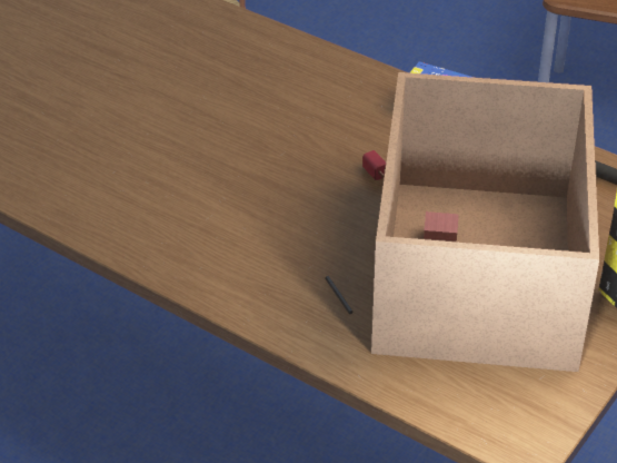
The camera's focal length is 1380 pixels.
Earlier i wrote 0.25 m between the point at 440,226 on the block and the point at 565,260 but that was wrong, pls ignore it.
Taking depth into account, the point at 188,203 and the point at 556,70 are 1.95 m apart.
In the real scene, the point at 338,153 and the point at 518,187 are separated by 0.32 m, point to point.
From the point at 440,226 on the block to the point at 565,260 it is 0.34 m.
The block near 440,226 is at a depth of 2.17 m.
